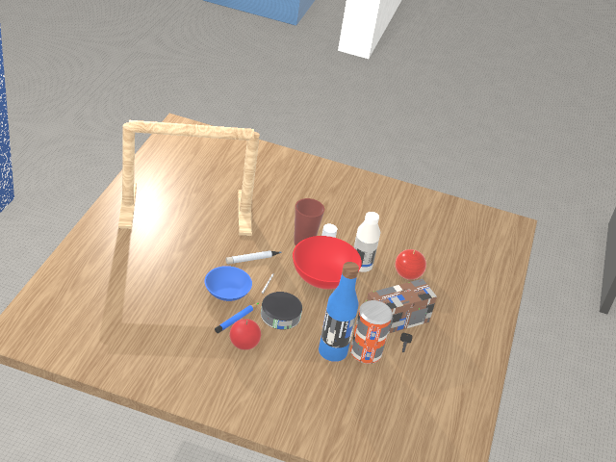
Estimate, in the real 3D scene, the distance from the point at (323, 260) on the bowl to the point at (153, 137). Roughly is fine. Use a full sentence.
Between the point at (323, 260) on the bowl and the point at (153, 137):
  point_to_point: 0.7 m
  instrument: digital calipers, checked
The Euclidean distance from the point at (323, 260) on the bowl to the point at (153, 137) measures 0.7 m.
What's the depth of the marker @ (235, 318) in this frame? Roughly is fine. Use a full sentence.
Seen from the camera, the marker @ (235, 318) lies at a depth of 2.3 m.
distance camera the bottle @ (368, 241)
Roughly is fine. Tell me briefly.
The depth of the bottle @ (368, 241) is 2.4 m.
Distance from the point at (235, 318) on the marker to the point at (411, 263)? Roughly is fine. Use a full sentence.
The direct distance between the point at (235, 318) on the marker and the point at (411, 263) works out to 0.5 m.
